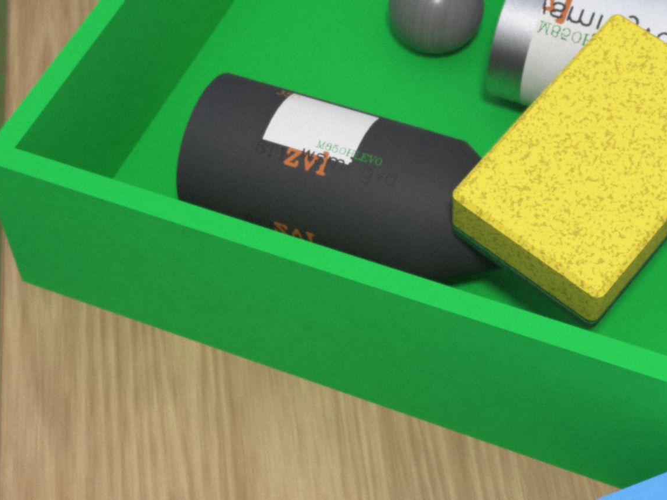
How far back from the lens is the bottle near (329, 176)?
53 cm.
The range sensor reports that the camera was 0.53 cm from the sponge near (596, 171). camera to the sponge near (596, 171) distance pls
About 49 cm, going by the photo. Is 0.53 cm a typo?
